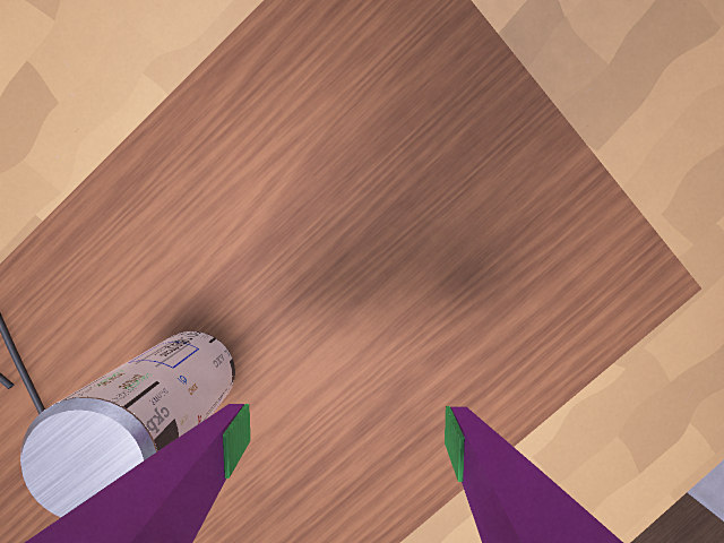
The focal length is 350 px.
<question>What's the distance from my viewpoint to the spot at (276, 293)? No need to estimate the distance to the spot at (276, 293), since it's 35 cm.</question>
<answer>35 cm.</answer>
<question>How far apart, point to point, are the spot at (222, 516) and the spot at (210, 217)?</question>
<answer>~31.4 cm.</answer>
